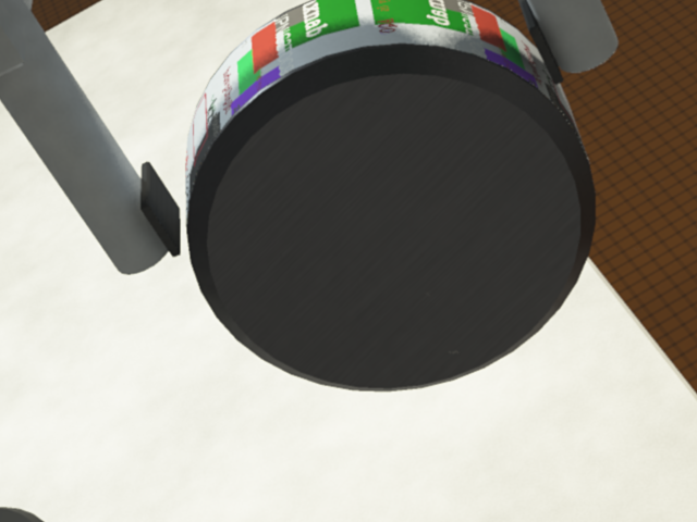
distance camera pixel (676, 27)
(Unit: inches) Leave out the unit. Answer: 109.8
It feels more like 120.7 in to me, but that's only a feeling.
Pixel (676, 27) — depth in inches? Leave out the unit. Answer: 109.8
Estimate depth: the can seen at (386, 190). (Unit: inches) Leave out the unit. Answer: 15.4
